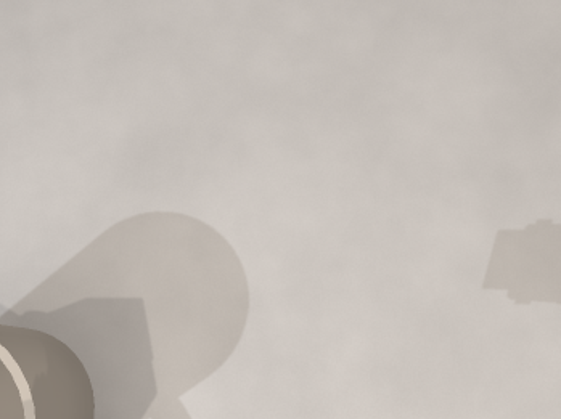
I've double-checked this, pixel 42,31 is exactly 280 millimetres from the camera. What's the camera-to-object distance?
280 millimetres from the camera.
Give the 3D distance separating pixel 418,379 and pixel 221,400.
Straight line: 75 millimetres.
